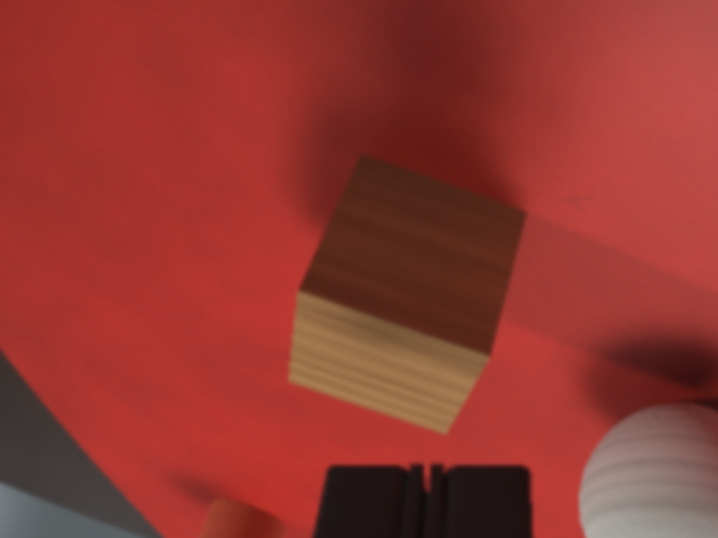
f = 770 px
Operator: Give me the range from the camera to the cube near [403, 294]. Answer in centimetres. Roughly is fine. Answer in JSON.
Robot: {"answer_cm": 12}
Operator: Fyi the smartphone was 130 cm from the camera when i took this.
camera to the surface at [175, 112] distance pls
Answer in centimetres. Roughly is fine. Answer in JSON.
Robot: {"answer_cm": 14}
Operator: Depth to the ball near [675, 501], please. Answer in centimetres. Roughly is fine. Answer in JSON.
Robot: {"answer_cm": 13}
